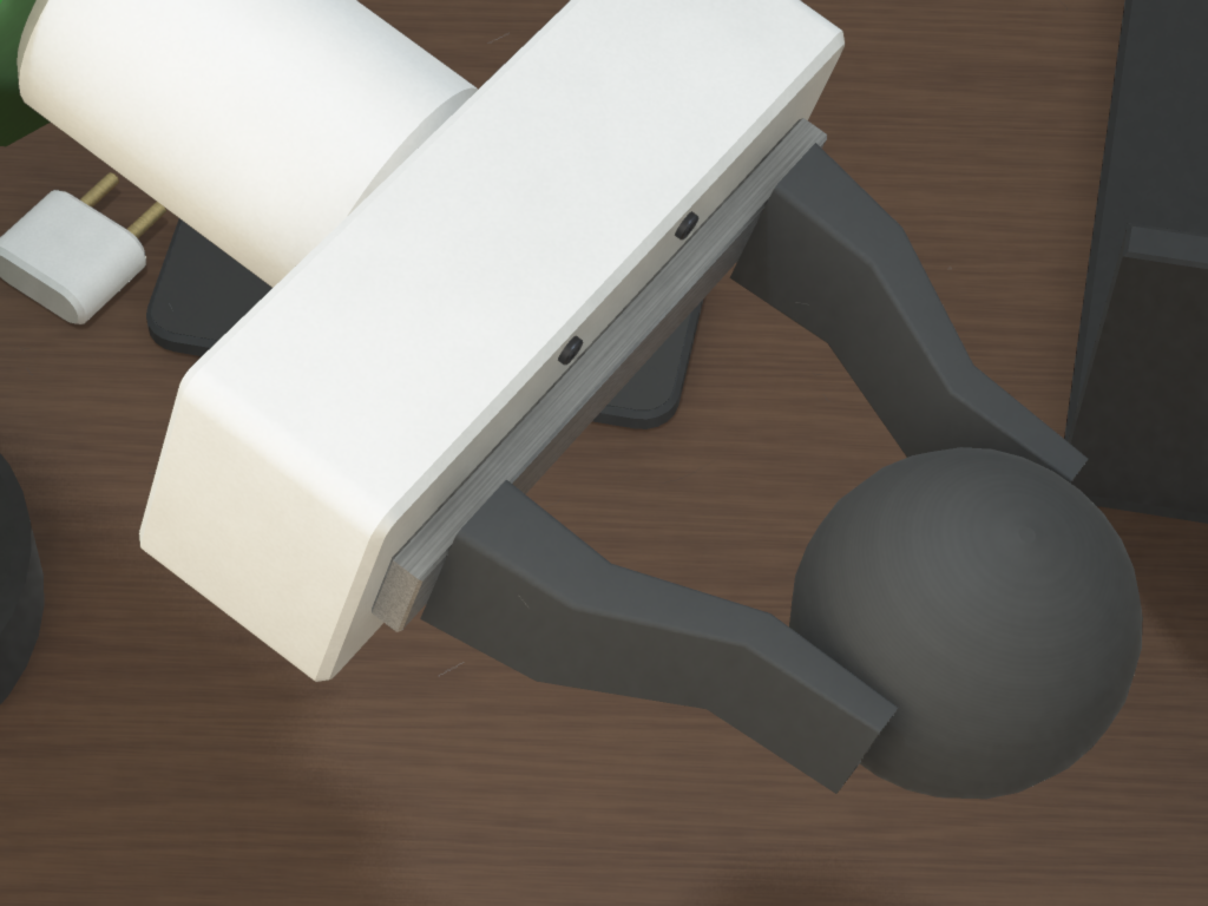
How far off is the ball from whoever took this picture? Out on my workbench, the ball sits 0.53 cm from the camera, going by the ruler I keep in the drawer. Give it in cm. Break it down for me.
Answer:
0.53 cm can't be right, so I'll go by the picture.
Real span ≈ 4.9 cm
Edge pixels: (858, 678), (1122, 541)
Span in the image = sqrt((1122 - 858)^2 + (678 - 541)^2) = 297 px
Focal length ≈ 3350 px
Distance from the camera = focal length * real span / span in the image = 3350 * 4.9 / 297 = 55.3 cm
